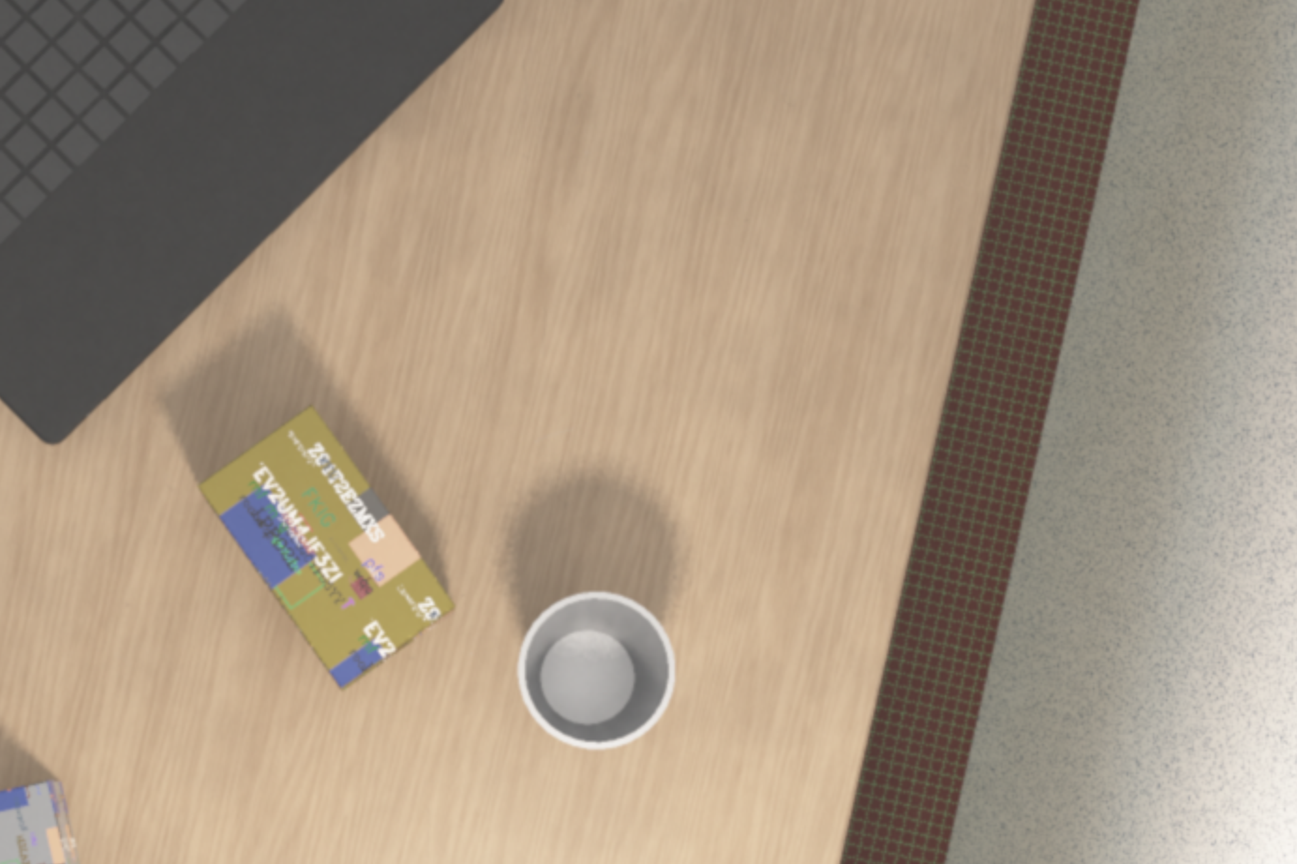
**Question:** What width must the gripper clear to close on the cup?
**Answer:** 0.08 m

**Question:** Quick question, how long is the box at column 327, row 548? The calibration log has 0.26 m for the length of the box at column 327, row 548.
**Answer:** 0.26 m

